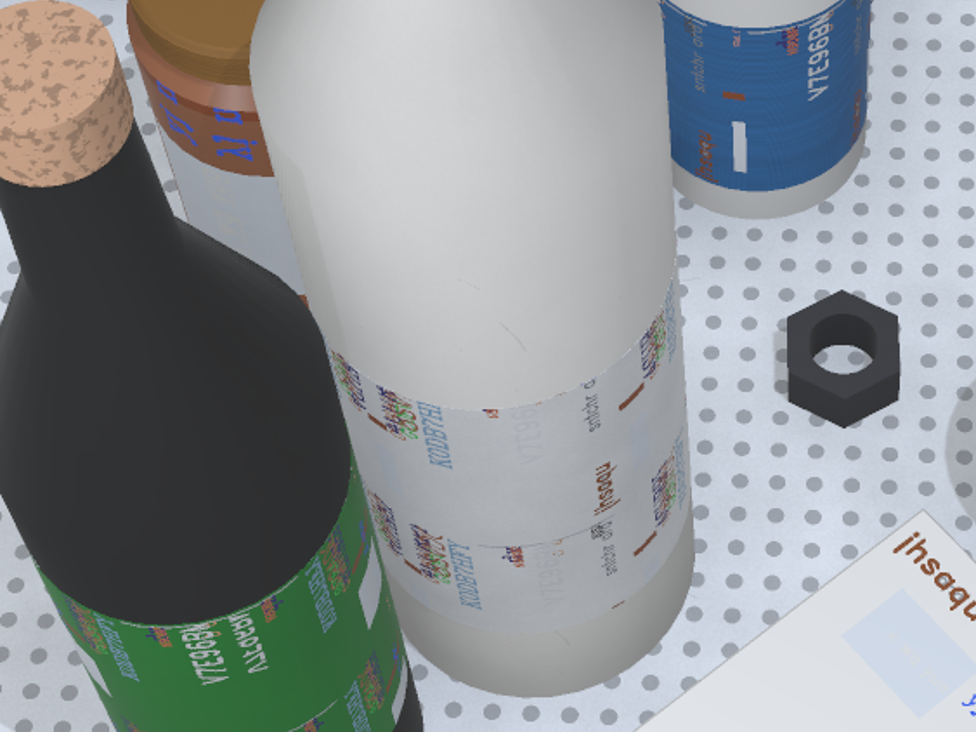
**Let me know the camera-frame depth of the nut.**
I'd estimate 81 cm.

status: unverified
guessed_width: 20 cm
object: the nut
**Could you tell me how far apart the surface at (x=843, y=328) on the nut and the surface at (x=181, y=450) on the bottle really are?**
28.6 cm or so.

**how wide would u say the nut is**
Close to 3.2 cm.

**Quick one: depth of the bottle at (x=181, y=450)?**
About 56.6 cm.

